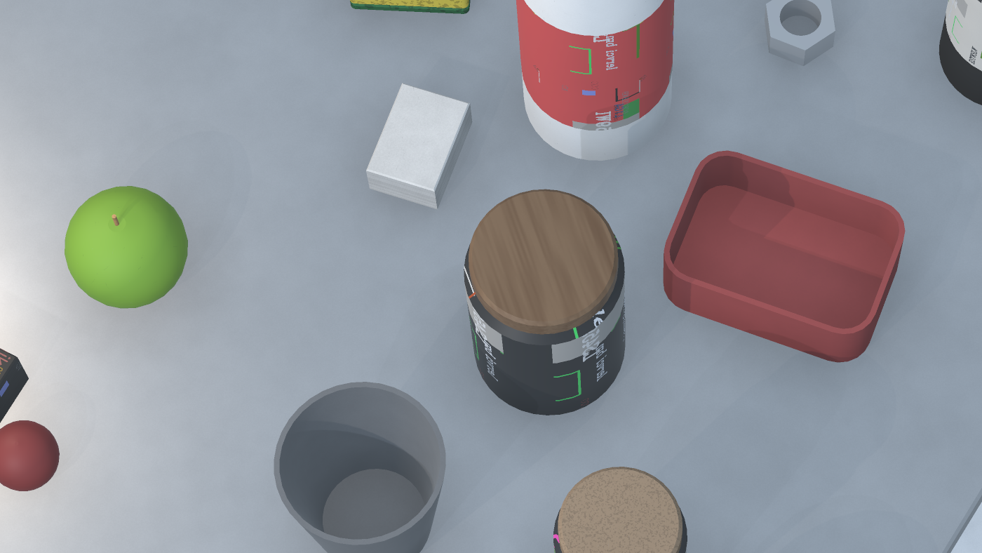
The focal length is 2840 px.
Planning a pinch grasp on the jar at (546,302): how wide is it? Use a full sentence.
The physical width of the jar at (546,302) comes out to 0.08m.
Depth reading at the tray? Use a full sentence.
The tray sits 1.64m from the camera.
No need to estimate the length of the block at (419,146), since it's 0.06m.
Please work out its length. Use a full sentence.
The true length of the block at (419,146), not its pixel size, is 0.06m.
